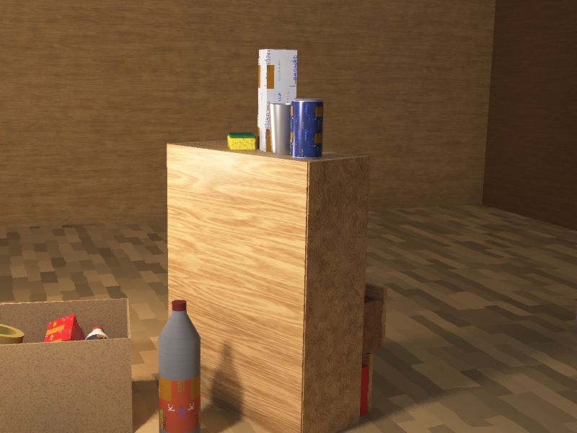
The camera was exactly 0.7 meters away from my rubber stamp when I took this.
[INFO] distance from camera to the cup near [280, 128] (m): 1.63
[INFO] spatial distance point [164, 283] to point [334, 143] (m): 1.79
